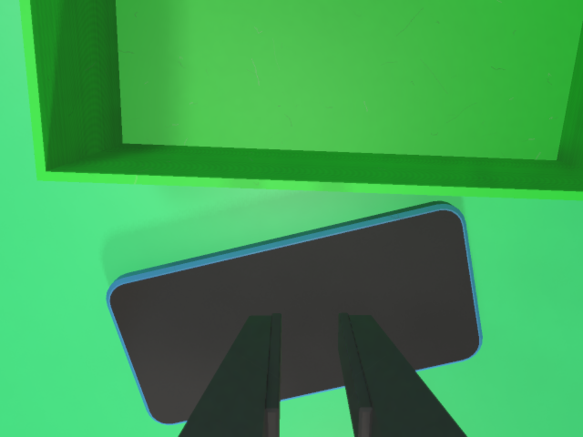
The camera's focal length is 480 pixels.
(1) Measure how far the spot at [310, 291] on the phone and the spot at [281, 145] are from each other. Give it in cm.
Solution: 5.7 centimeters
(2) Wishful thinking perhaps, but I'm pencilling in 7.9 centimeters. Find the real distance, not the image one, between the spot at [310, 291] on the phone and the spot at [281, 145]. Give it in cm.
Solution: 5.7 centimeters
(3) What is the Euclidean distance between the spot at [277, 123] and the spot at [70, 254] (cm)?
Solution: 9.6 centimeters
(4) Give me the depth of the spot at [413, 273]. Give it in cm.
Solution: 18.5 centimeters
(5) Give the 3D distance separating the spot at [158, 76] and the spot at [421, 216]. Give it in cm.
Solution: 10.7 centimeters
